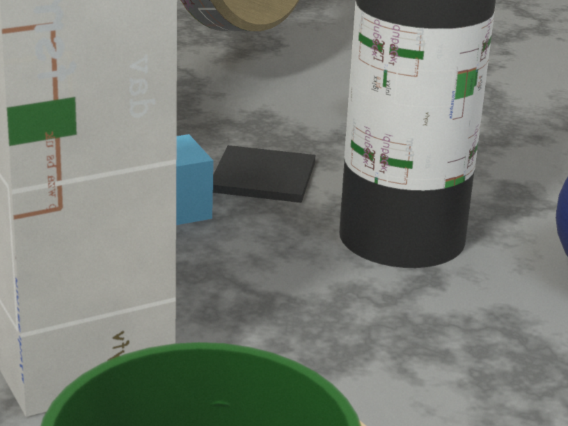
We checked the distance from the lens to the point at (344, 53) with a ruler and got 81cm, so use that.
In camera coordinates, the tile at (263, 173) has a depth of 64.4cm.
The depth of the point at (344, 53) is 81cm.
